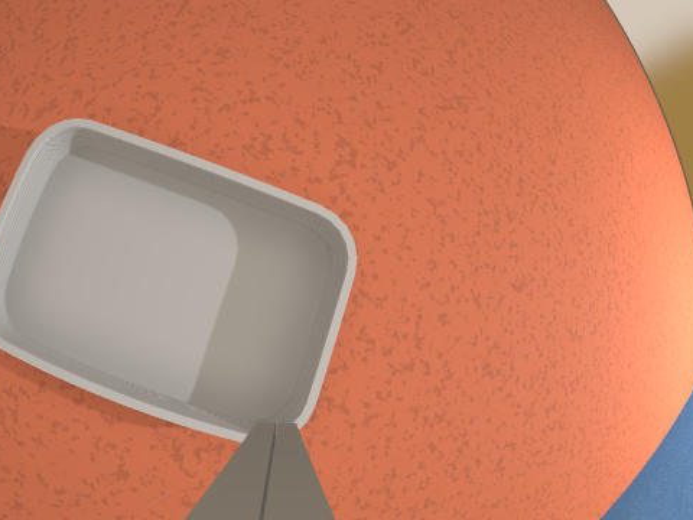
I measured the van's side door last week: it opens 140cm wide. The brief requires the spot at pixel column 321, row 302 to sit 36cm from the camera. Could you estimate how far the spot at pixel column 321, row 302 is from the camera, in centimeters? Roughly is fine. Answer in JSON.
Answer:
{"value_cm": 28}
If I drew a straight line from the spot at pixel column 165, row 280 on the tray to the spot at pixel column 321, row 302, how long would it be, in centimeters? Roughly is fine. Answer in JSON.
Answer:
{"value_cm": 12}
